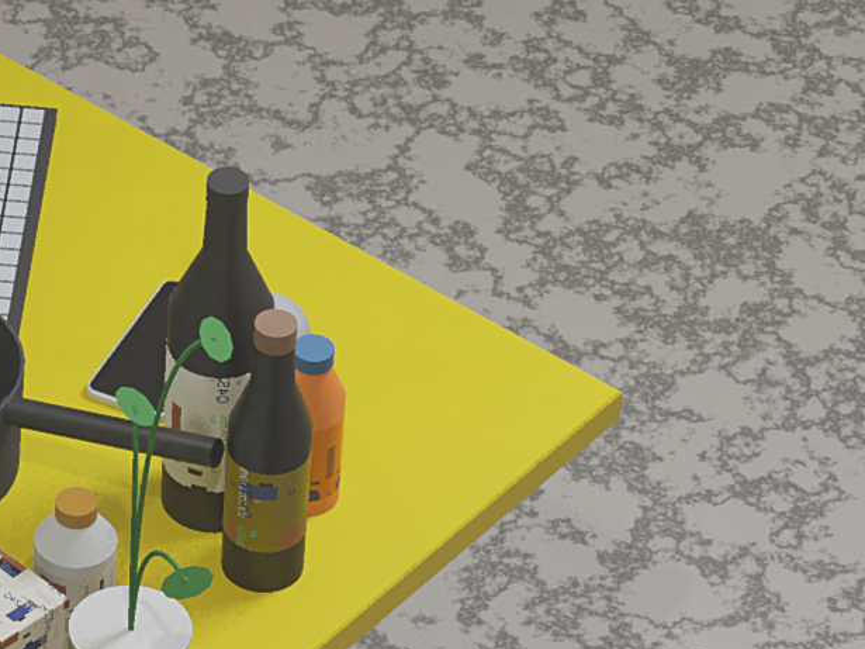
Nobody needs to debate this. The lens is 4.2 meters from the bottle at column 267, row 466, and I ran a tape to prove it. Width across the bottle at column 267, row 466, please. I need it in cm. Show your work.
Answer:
Distance ≈ 420.0 cm (as stated)
Opposite edges: (226, 448), (309, 453)
Size in pixels = √((309 - 226)² + (453 - 448)²) = 83 px
Focal length ≈ 5910 px
Real size = distance · size in pixels / focal length = 420.0 · 83 / 5910 = 5.9 cm
